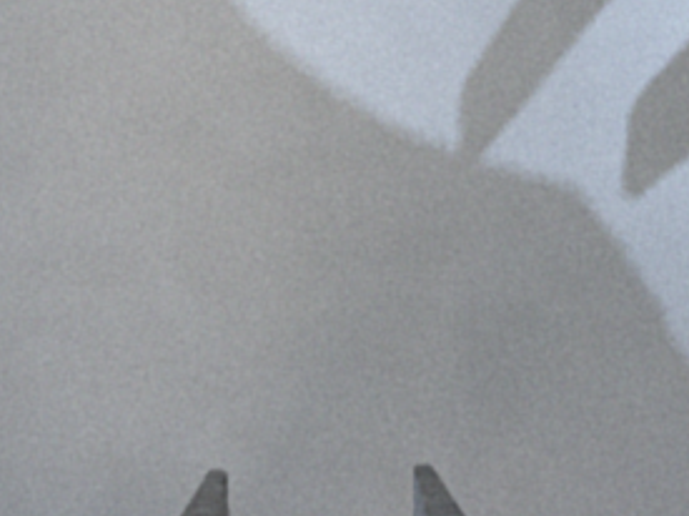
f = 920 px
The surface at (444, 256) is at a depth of 16.7 cm.
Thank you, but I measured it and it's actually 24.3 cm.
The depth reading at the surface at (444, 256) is 24.3 cm.
